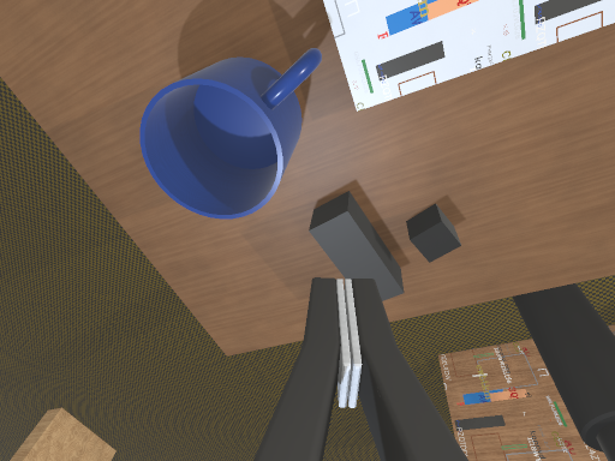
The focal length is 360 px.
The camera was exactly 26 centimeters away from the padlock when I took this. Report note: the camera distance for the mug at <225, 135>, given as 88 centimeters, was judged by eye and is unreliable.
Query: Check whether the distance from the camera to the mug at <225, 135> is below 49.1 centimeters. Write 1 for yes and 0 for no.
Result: 1
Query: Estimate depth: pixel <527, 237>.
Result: 30.3 centimeters
